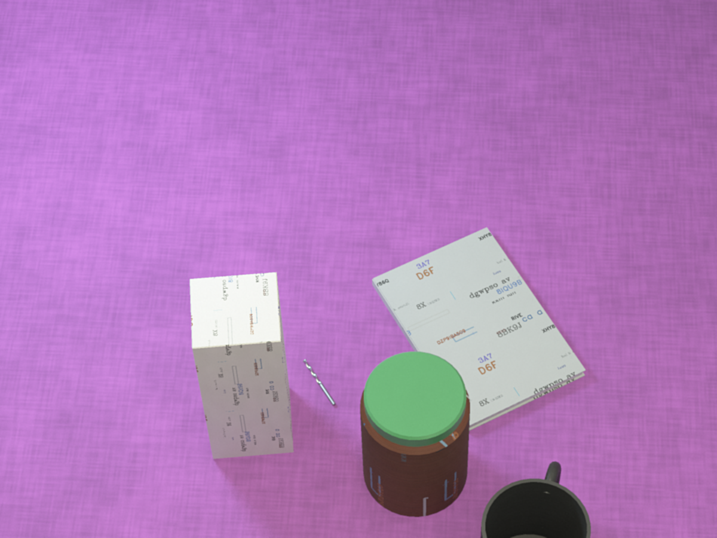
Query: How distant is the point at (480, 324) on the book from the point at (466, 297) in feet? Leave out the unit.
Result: 0.1
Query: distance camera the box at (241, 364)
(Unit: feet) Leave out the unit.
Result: 5
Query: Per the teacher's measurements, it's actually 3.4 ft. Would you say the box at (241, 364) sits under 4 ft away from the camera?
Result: Yes.
